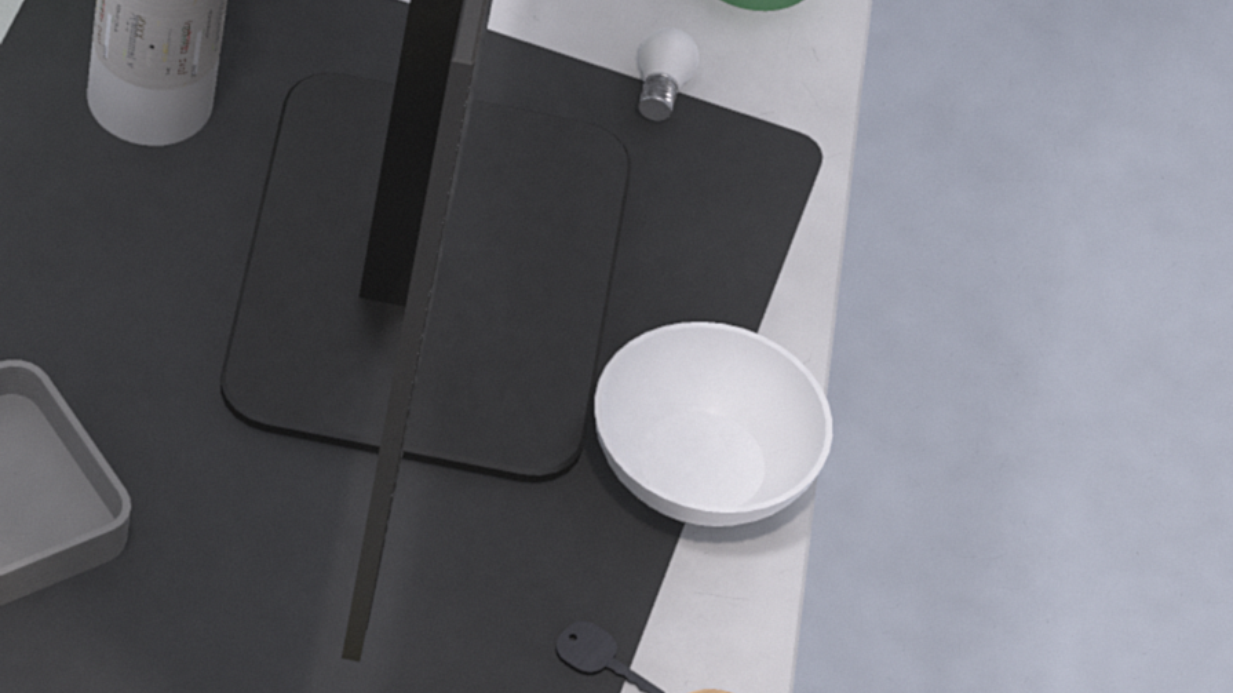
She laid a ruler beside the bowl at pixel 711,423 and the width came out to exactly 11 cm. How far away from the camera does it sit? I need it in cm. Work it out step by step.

Actual size ~ 11.0 cm (as stated)
Opposite edges: (595, 424), (831, 424)
Apparent size = 831 - 595 = 236 px
Focal length ~ 5340 px
Depth = focal length * actual size / apparent size = 5340 * 11.0 / 236 = 248.9 cm
